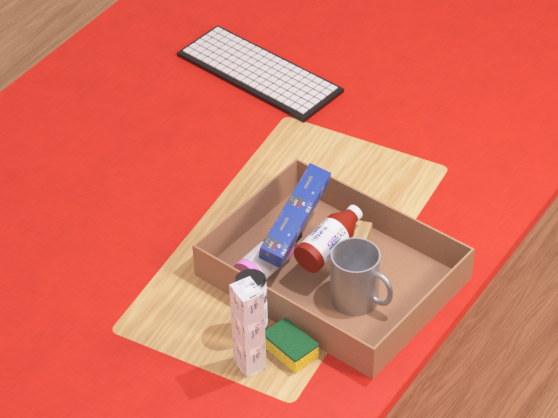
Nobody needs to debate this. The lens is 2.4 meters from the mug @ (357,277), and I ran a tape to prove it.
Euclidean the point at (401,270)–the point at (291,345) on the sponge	0.29 meters.
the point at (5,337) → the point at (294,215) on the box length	0.55 meters.
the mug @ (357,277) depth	2.4 meters.
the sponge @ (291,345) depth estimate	2.38 meters.
